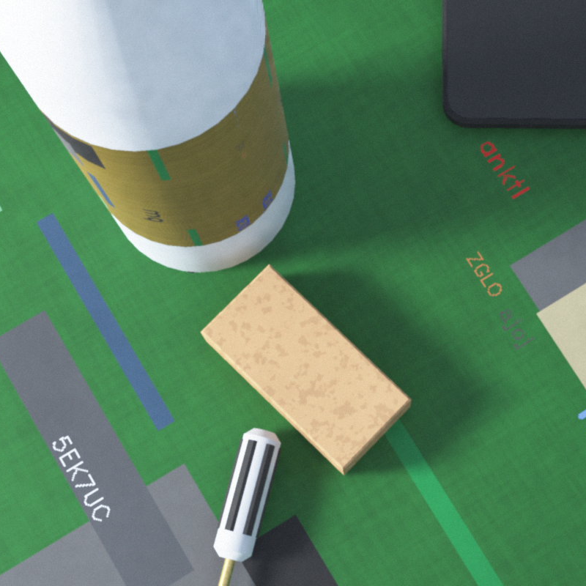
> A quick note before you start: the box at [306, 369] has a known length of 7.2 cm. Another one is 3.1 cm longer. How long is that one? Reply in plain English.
It works out to 10.3 cm.
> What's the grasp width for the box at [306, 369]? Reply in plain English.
3.5 cm wide.
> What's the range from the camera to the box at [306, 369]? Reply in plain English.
It's 48.4 cm away.
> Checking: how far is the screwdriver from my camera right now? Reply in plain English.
47.9 cm.
